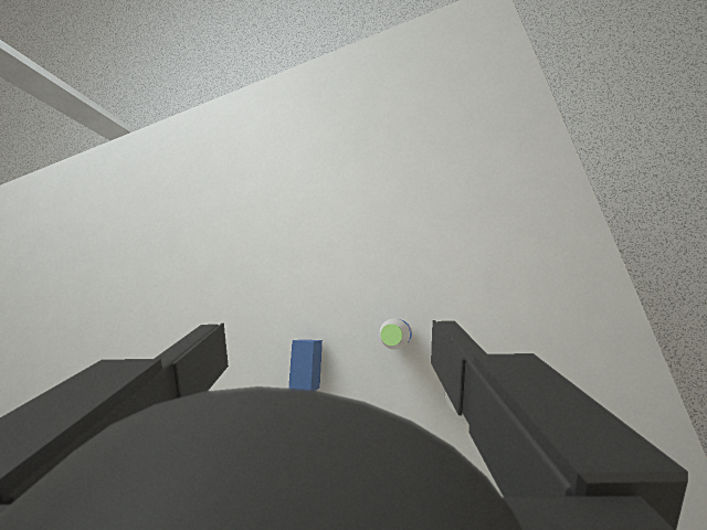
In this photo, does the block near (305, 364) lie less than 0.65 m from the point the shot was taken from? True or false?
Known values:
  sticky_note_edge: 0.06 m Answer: true
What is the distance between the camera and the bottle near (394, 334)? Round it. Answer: 0.39 m
